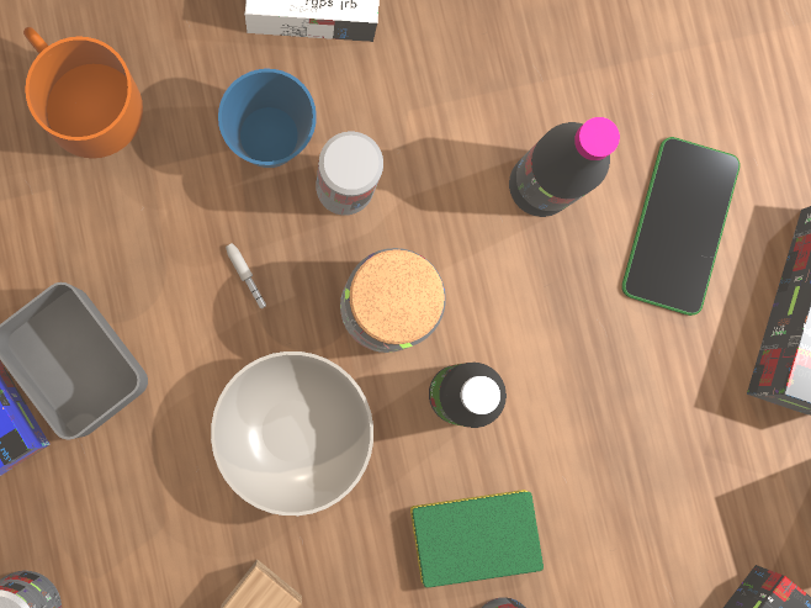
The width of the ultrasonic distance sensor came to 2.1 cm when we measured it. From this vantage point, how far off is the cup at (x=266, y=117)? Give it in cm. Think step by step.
Physical size ≈ 9.1 cm
Endpoints: (227, 89), (308, 144)
Size in the image = sqrt((308 - 227)^2 + (144 - 89)^2) = 98 px
Focal length ≈ 1320 px
Distance from the camera = focal length * physical size / size in the image = 1320 * 9.1 / 98 = 122.6 cm
